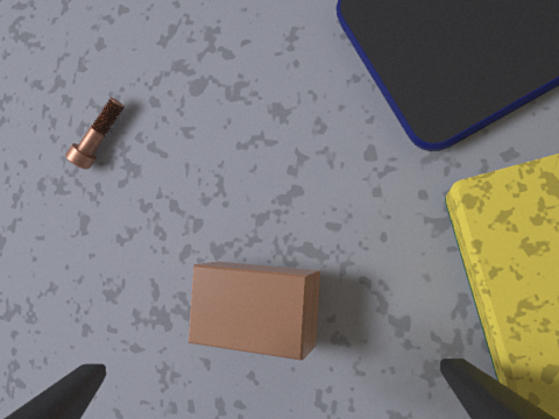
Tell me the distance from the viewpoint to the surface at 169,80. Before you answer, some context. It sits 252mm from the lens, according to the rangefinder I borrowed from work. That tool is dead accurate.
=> 252mm.
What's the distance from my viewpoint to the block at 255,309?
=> 200mm.
